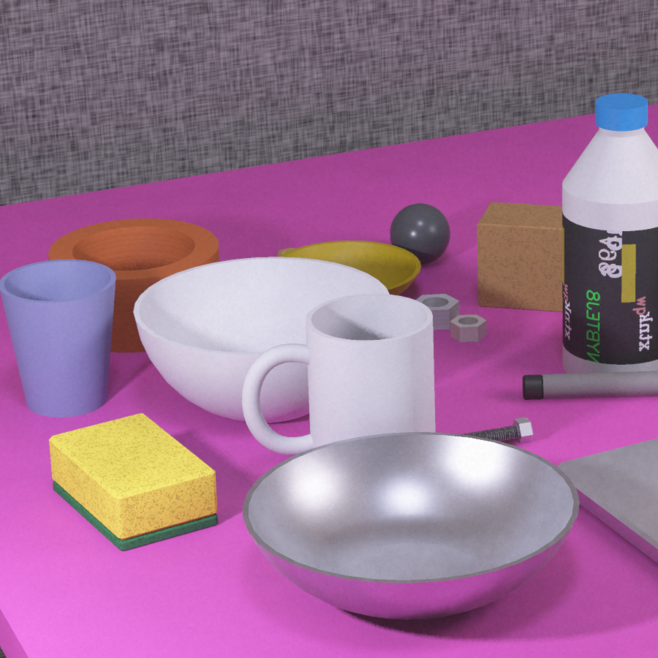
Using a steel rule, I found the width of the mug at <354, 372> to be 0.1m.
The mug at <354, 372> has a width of 0.1m.
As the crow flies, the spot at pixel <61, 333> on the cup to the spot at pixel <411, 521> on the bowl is 0.25m.
